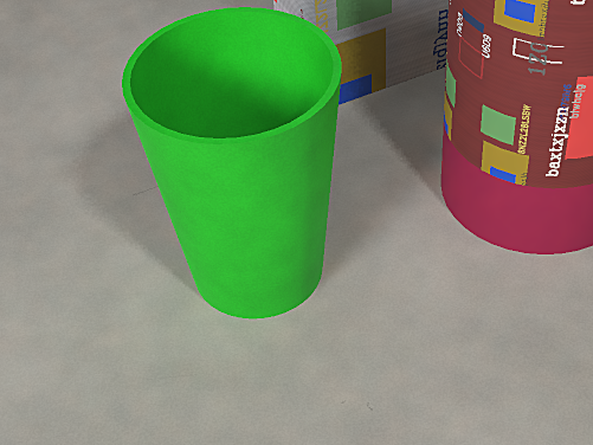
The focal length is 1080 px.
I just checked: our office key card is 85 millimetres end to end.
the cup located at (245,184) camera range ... 385 millimetres.
